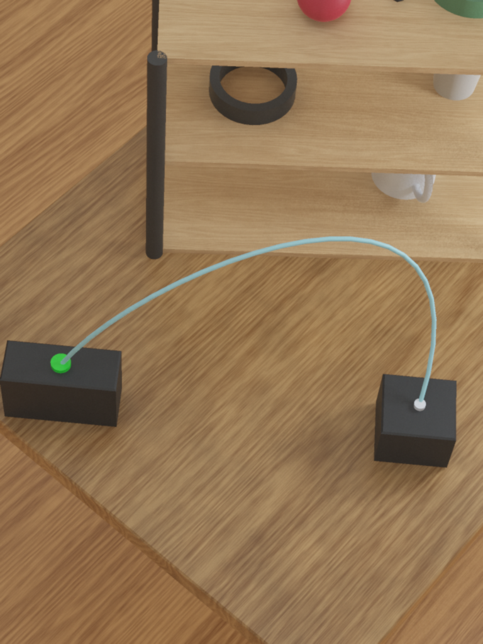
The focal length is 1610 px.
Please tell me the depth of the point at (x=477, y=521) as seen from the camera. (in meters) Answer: ~1.72 m
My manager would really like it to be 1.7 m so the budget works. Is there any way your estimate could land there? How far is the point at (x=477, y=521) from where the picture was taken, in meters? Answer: ~1.72 m
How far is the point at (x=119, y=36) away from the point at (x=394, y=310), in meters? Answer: ~1.29 m
